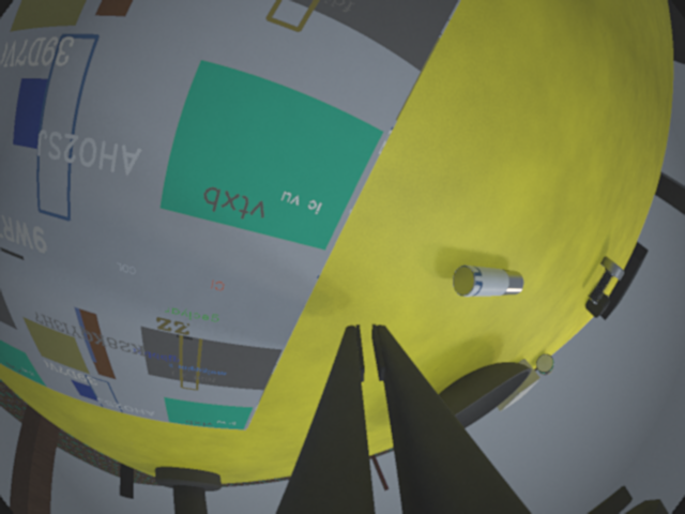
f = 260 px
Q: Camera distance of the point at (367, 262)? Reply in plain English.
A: Looks like 0.096 m.
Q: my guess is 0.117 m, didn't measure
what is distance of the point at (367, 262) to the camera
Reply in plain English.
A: The camera is 0.096 m from the point at (367, 262).
